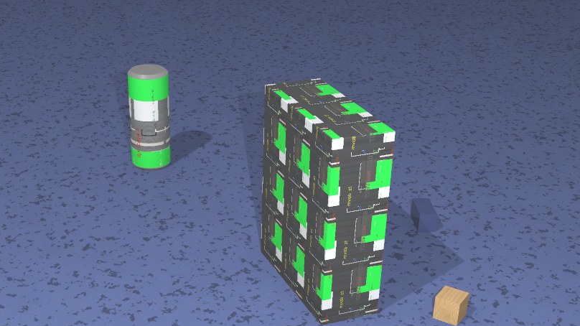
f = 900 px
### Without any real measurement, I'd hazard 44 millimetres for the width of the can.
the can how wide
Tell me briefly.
Somewhere near 51 millimetres.

